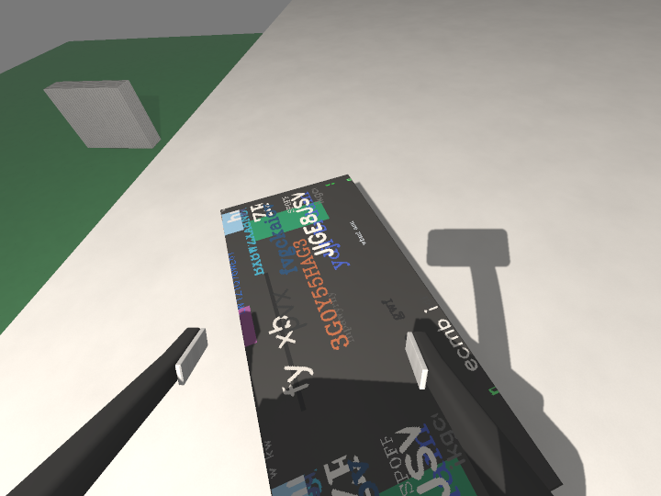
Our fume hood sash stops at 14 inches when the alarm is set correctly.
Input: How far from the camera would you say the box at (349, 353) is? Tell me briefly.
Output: The box at (349, 353) is at a depth of 6.7 inches.
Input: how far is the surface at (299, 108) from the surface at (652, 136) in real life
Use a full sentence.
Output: In the real scene, the surface at (652, 136) and the surface at (299, 108) are separated by 17.6 inches, point to point.
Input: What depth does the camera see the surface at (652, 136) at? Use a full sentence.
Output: Measured from the camera, the surface at (652, 136) is 13.7 inches away.
